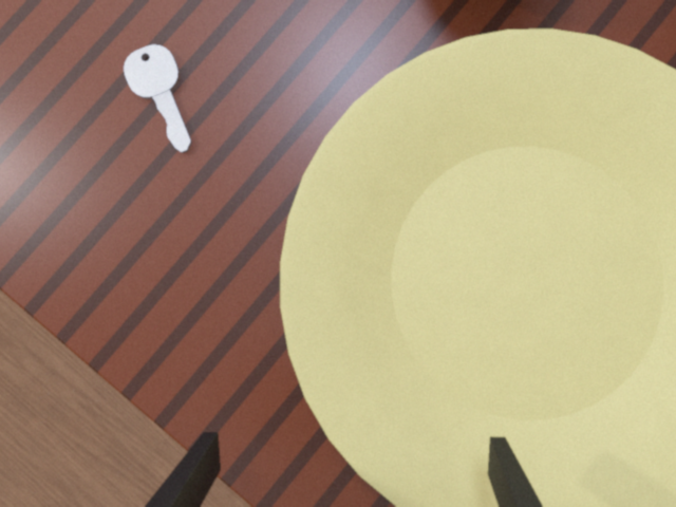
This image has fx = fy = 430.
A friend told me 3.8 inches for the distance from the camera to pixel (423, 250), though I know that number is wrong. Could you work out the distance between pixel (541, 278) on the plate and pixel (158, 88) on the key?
7.5 inches.
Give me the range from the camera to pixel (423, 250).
7.3 inches.
